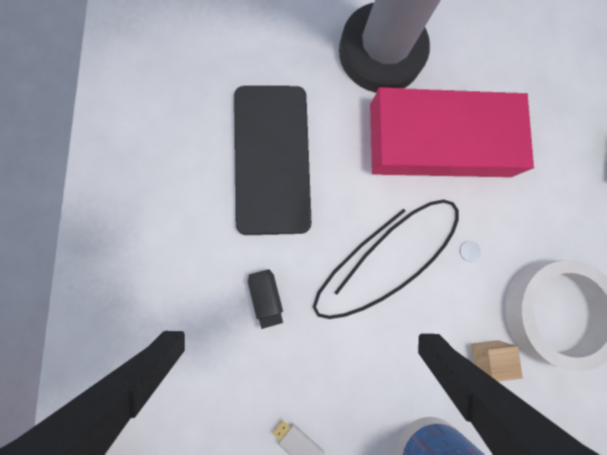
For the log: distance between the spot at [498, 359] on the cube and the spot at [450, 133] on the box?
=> 0.206 m
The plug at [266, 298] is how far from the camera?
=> 0.307 m
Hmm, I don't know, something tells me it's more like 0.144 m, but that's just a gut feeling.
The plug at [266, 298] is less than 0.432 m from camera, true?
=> yes
